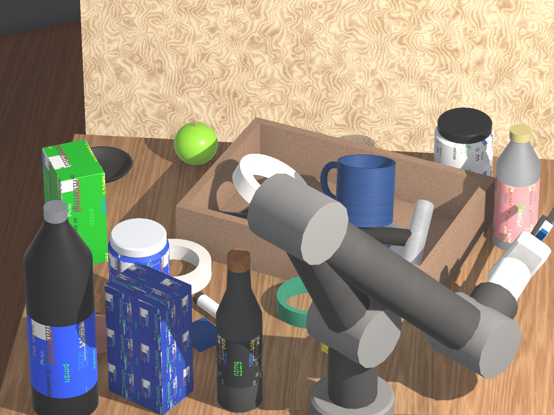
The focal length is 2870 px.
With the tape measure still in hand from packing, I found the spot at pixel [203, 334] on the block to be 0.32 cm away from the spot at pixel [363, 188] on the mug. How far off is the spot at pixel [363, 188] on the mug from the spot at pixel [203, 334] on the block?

That 0.32 cm doesn't fit this picture. I'd estimate 0.32 metres.

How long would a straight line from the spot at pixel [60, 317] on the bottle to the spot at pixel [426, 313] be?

0.47 metres

